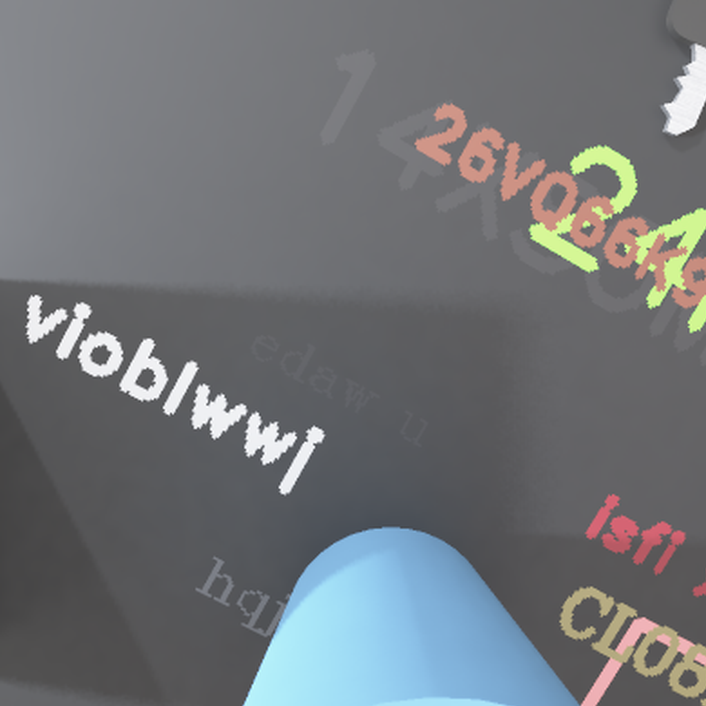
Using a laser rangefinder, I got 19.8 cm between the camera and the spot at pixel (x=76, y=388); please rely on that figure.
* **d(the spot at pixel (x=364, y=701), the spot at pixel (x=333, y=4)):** 13.8 cm.
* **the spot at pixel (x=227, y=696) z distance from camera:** 20.8 cm.
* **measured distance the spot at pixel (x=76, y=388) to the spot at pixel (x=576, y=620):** 12.3 cm.
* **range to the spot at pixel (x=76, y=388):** 19.8 cm.
